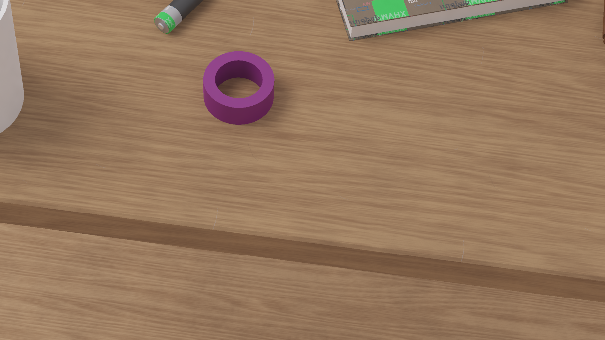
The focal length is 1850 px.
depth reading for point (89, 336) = 205 cm
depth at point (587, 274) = 118.8 cm
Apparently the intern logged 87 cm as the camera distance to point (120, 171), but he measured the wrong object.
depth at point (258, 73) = 125.3 cm
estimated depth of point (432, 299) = 209.1 cm
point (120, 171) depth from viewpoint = 122.1 cm
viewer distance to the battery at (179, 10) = 128.3 cm
